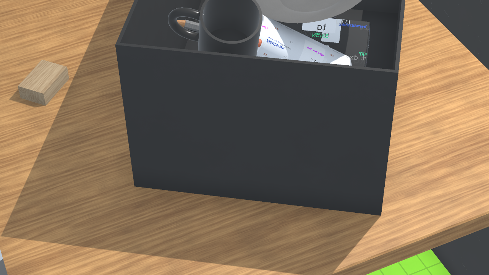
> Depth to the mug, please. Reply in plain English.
It's roughly 113.4 centimeters from the lens.
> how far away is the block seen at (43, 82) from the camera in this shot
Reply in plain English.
131.1 centimeters, roughly.
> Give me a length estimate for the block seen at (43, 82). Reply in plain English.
It's 6.5 centimeters long.
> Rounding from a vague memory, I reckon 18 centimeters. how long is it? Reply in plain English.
It's about 6.5 centimeters long.
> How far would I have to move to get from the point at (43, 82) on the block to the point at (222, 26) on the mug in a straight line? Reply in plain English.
Roughly 30.5 centimeters.
